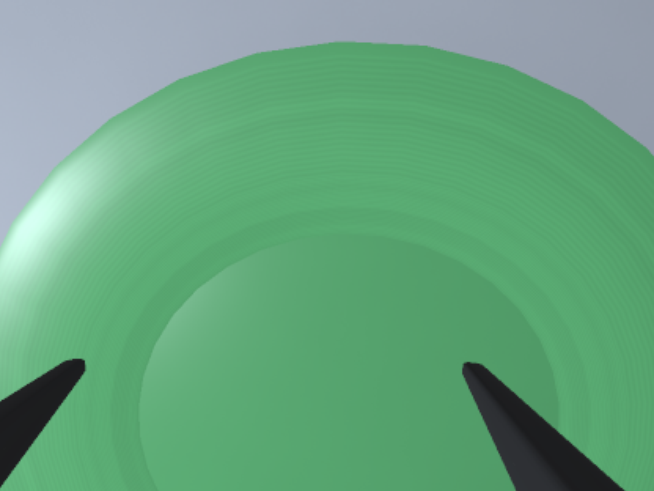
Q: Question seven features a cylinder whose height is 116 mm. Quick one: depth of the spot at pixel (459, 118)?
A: 139 mm
